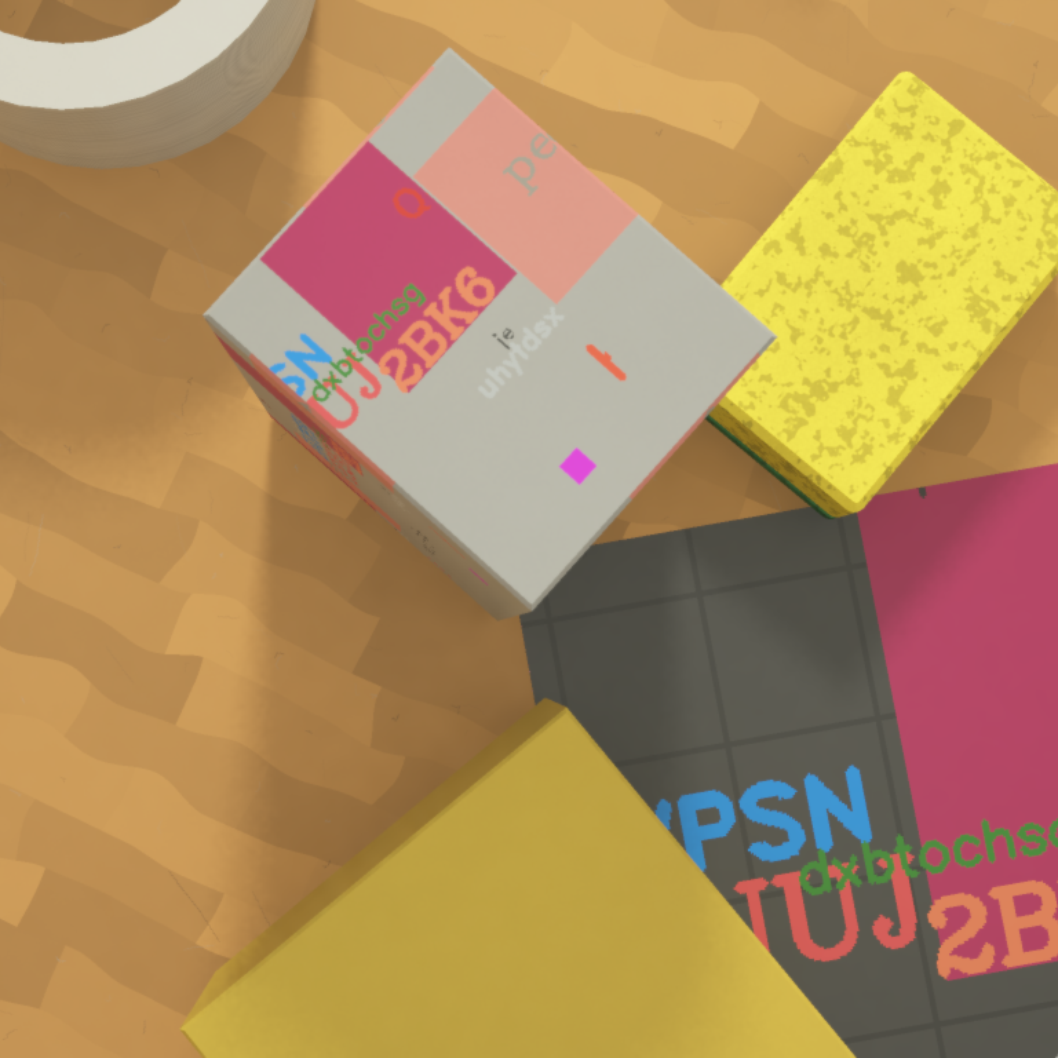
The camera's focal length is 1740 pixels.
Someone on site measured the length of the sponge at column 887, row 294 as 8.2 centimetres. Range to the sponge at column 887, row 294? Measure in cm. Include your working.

True size = 8.2 cm (from the question)
Edges: (745, 453), (1000, 145)
Apparent size = √((1000 − 745)² + (453 − 145)²) = 400 px
Distance from the camera = focal length × true size ÷ apparent size = 1740 × 8.2 ÷ 400 = 35.7 cm
